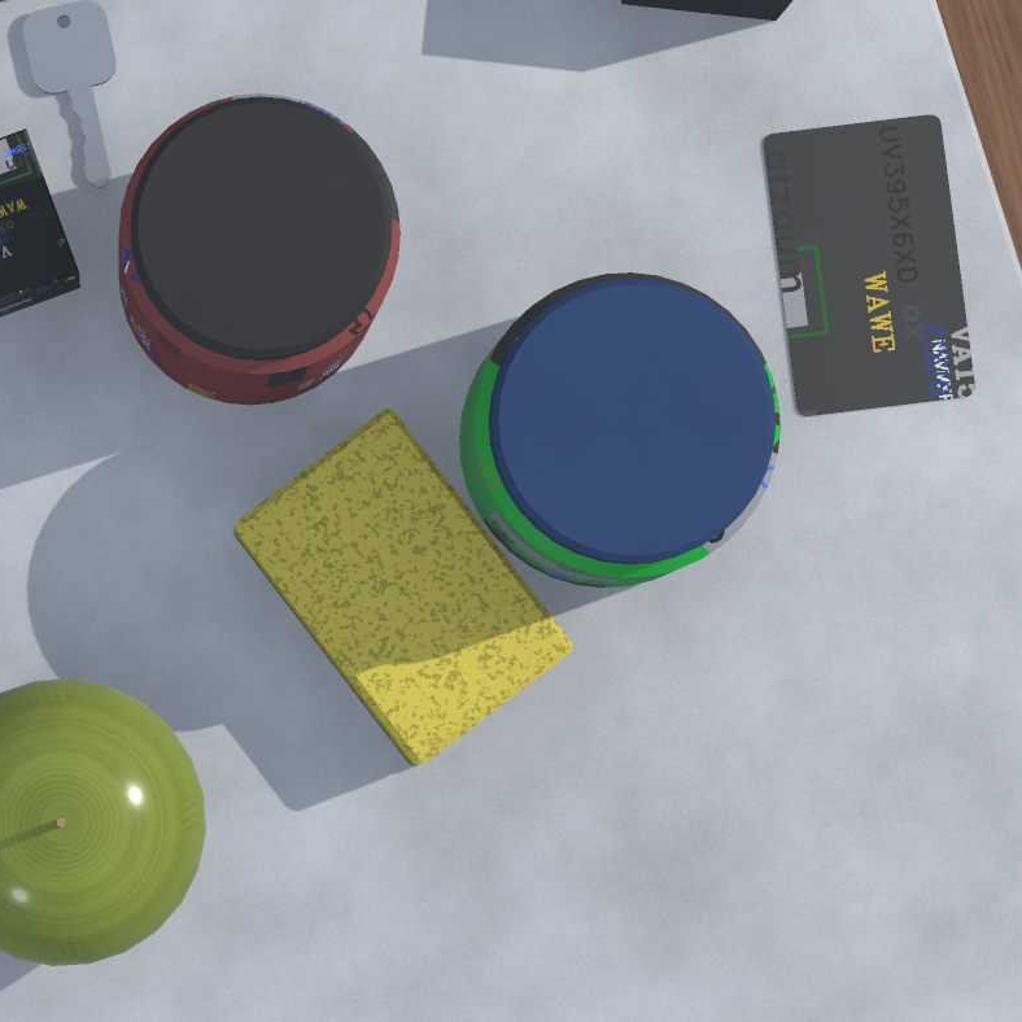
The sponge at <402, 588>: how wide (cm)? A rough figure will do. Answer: roughly 6 centimeters
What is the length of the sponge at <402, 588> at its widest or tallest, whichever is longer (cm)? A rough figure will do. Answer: roughly 9 centimeters
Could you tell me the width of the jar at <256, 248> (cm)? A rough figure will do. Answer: roughly 8 centimeters
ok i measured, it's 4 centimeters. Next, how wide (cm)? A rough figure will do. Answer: 4 centimeters
